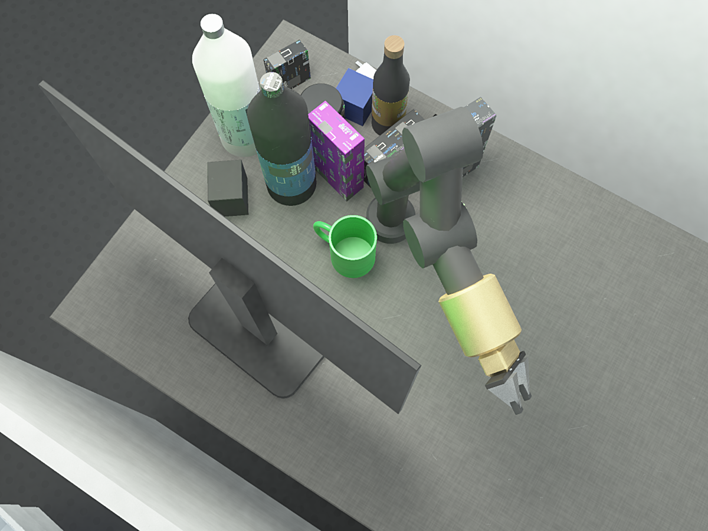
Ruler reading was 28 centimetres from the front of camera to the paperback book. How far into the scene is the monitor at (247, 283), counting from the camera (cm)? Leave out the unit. 88.9
